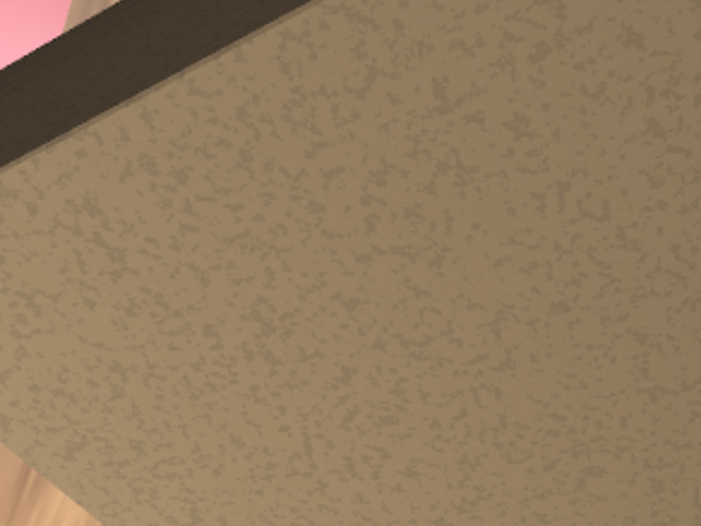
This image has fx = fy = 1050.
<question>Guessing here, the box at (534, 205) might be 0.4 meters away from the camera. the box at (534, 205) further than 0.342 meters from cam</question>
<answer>No</answer>
